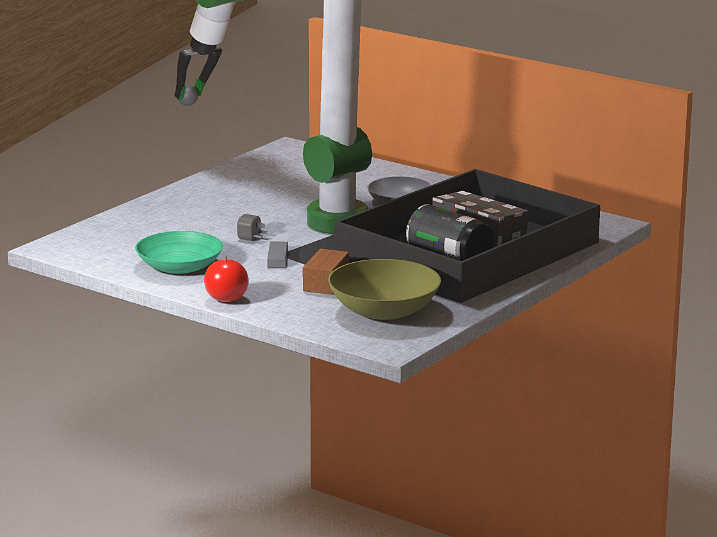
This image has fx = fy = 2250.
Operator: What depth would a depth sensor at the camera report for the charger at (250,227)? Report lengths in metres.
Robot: Approximately 4.16 metres
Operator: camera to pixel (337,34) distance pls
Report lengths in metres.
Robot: Approximately 4.09 metres
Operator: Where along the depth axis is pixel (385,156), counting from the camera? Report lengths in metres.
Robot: Approximately 4.74 metres
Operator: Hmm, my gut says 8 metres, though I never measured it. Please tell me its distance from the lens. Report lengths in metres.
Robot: Approximately 4.74 metres
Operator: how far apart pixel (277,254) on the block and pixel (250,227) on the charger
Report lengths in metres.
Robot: Approximately 0.12 metres
